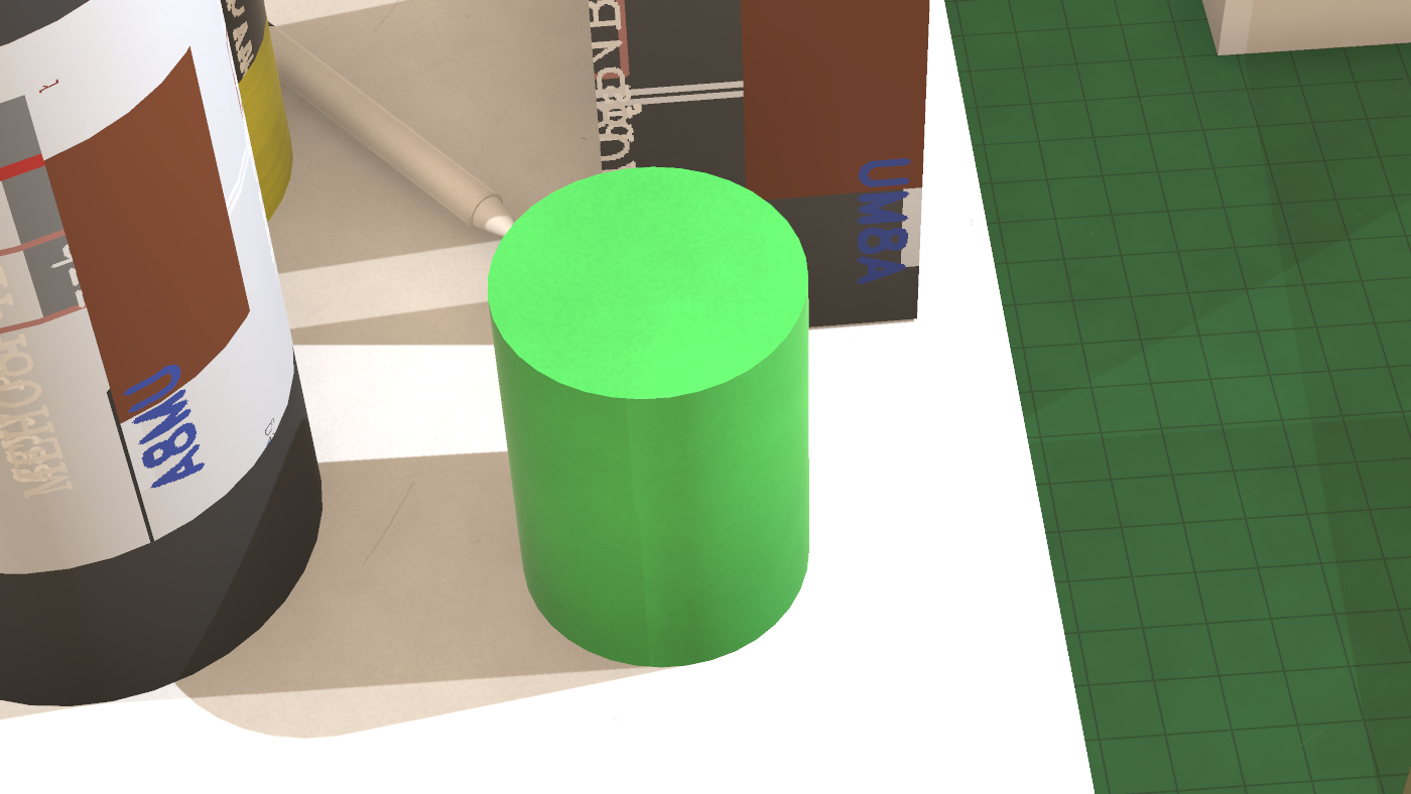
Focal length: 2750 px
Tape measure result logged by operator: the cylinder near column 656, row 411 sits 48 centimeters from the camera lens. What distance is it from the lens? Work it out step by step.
Distance from the camera = 48.0 cm (from the question)
Answer: 48.0 cm
